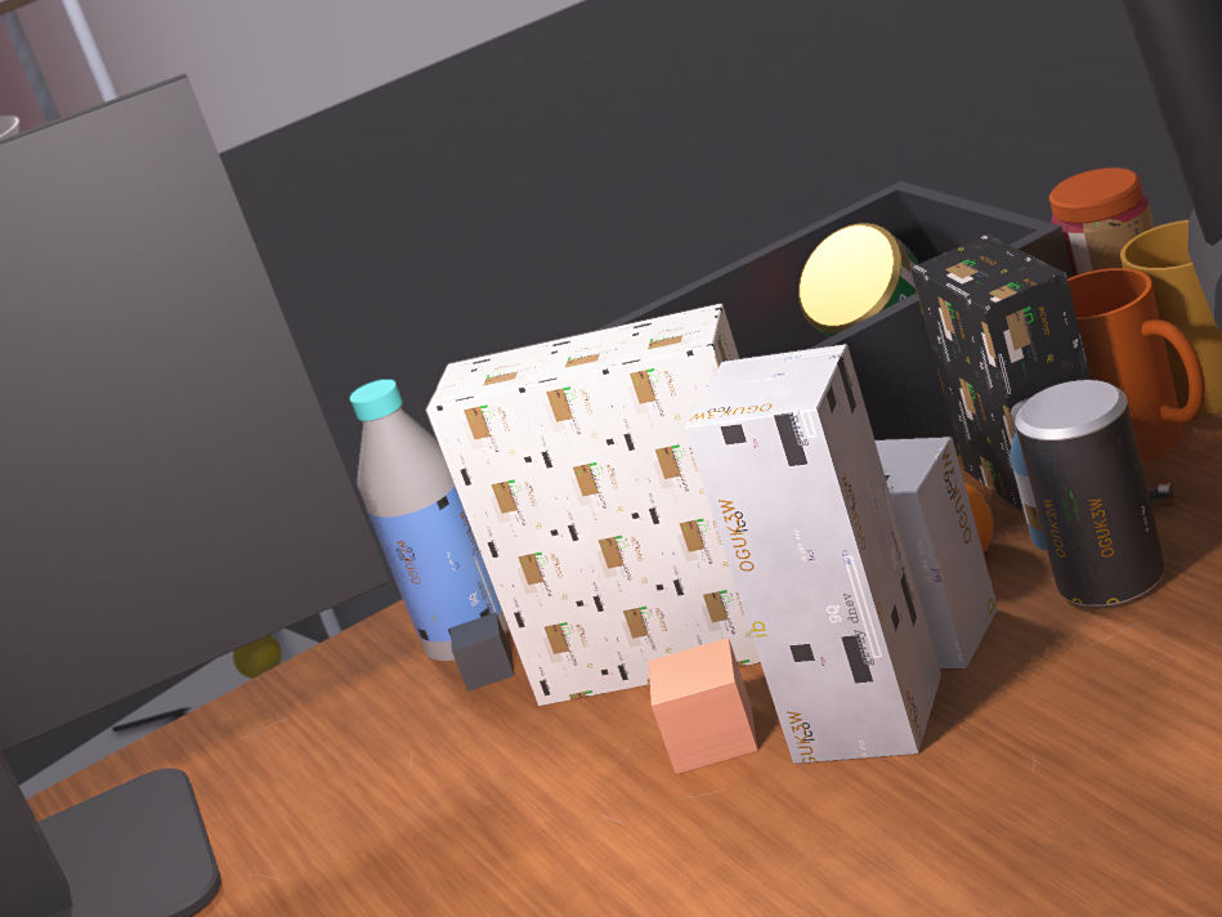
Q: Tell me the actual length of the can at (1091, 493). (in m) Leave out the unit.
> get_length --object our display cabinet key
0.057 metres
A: 0.13
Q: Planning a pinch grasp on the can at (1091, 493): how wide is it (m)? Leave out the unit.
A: 0.06
